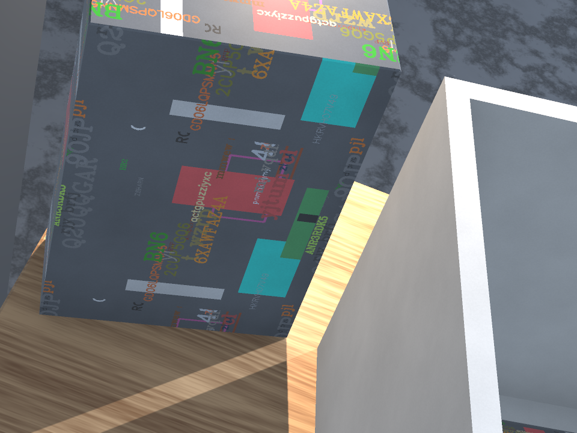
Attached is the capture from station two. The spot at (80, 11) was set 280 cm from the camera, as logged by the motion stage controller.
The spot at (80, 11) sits 280 cm from the camera.
